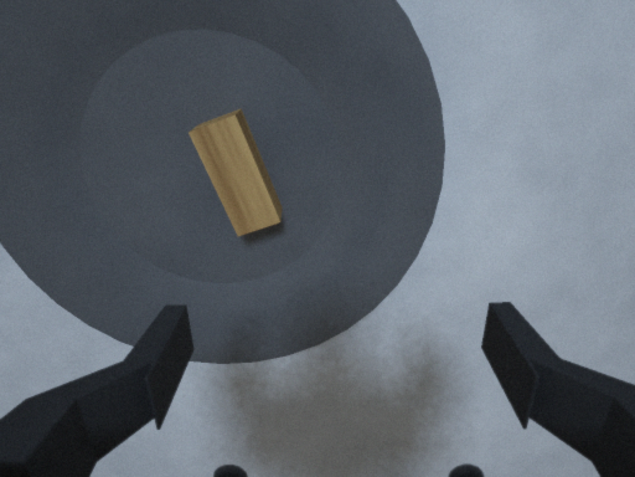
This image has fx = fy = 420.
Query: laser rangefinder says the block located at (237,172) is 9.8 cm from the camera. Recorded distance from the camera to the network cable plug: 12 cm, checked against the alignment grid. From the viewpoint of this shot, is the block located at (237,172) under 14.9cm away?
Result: Yes
